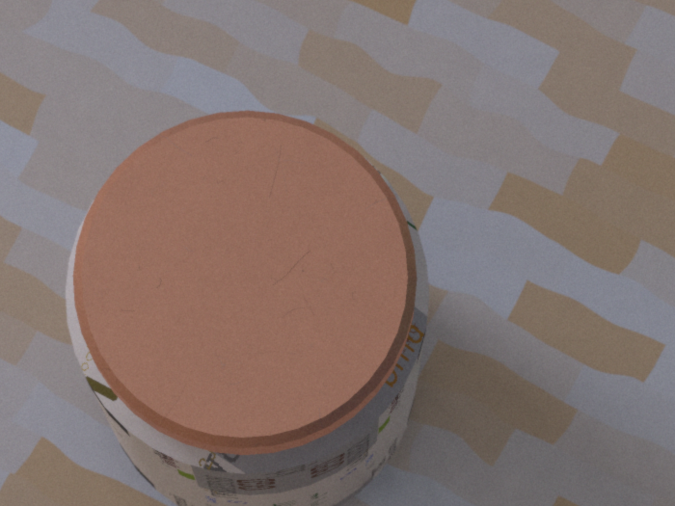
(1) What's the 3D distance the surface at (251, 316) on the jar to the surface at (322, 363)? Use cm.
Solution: 1.8 cm.
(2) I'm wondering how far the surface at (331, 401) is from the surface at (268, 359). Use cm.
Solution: 1.6 cm.
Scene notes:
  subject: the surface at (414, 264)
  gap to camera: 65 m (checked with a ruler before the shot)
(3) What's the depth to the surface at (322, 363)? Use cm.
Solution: 64.6 cm.
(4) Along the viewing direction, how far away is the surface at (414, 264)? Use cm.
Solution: I think there's been a mix-up: it looks like 65.2 cm, not 65 m.
